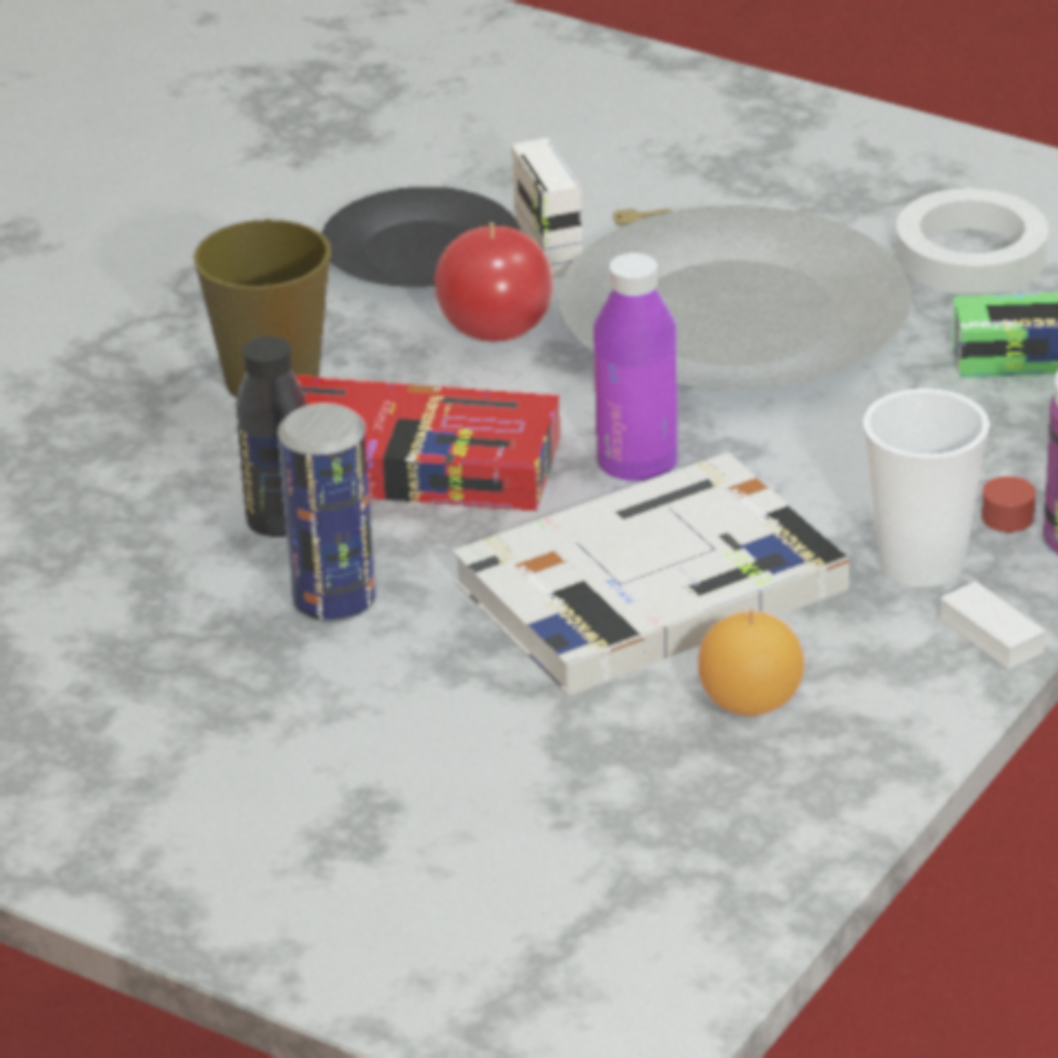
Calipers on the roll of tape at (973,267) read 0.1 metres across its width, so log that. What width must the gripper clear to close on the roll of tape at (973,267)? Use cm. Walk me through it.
Real size = 10.0 cm (given)
No estimate is needed, so the answer is 10.0 cm.
